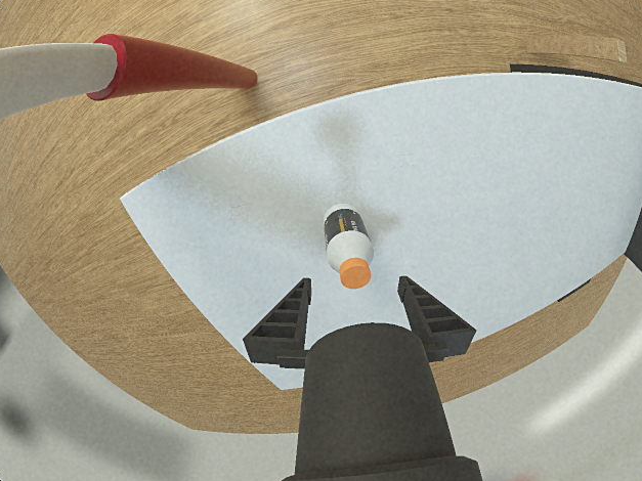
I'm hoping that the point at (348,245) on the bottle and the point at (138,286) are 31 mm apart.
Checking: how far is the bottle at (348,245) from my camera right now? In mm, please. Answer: 248
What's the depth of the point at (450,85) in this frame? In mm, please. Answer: 233
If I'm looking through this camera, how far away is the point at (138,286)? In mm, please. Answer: 1494
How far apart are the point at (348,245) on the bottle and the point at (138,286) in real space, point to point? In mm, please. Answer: 1885
